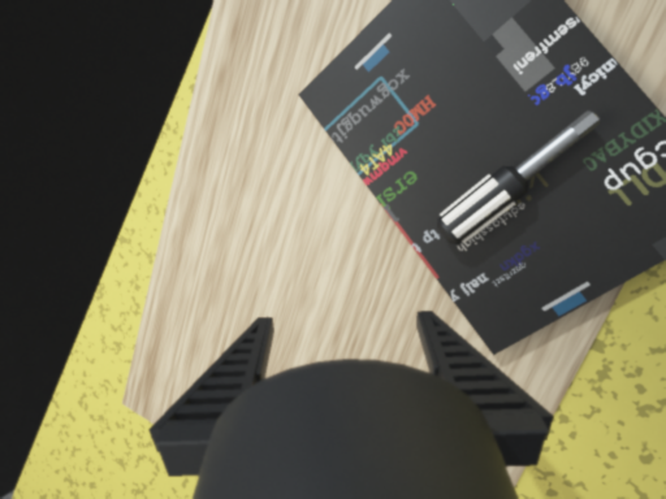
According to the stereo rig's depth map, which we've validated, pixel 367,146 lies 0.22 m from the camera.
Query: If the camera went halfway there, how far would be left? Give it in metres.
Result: That comes to 0.11 m.
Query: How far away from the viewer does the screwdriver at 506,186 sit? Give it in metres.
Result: The screwdriver at 506,186 is at a depth of 0.183 m.
